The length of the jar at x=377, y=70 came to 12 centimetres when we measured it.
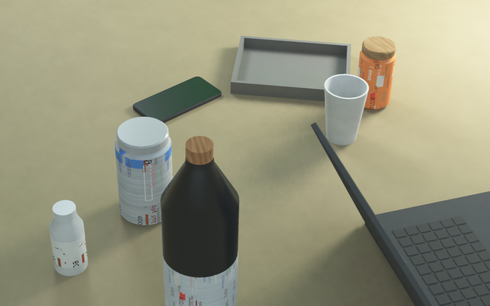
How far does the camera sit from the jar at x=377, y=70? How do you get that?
Actual size = 12.0 cm (as stated)
Edge pixels: (370, 109), (380, 36)
Size in the image = sqrt((380 - 370)^2 + (109 - 36)^2) = 74 px
Focal length ≈ 930 px
Depth = focal length * actual size / size in the image = 930 * 12.0 / 74 = 150.8 cm
